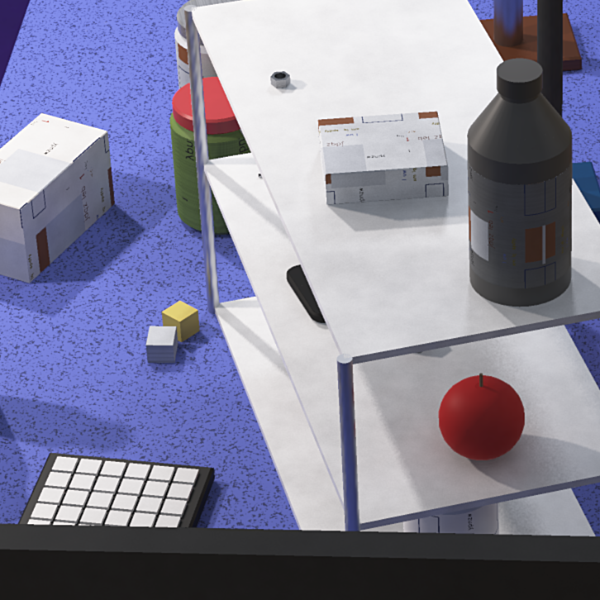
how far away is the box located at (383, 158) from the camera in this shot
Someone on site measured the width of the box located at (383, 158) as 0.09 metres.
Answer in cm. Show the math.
True size = 9.0 cm (your figure)
Edge pixels: (322, 162), (444, 153)
Size in the image = √((444 - 322)² + (162 - 153)²) = 122 px
Focal length ≈ 3020 px
Distance from the camera = focal length × true size / size in the image = 3020 × 9.0 / 122 = 222.8 cm
